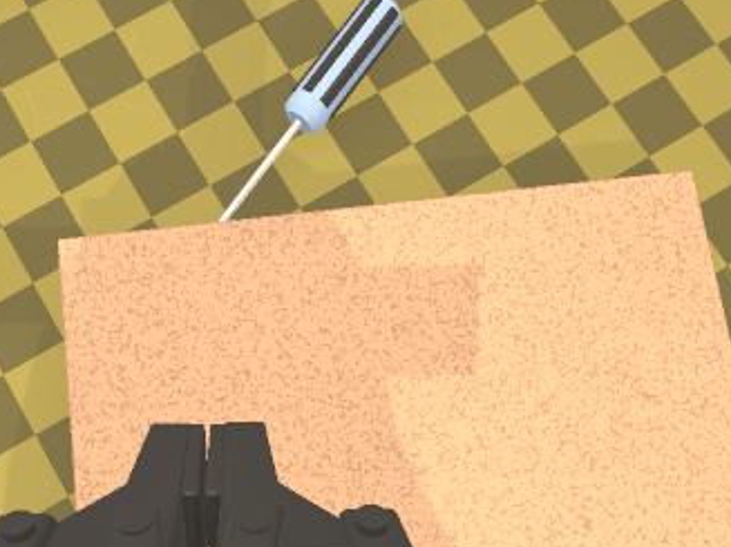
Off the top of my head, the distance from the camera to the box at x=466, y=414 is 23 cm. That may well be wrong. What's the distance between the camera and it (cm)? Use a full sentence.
The depth at the box at x=466, y=414 is 26.4 cm.
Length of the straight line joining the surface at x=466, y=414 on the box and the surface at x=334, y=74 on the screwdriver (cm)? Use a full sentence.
The 3D distance between the surface at x=466, y=414 on the box and the surface at x=334, y=74 on the screwdriver comes to 17 cm.
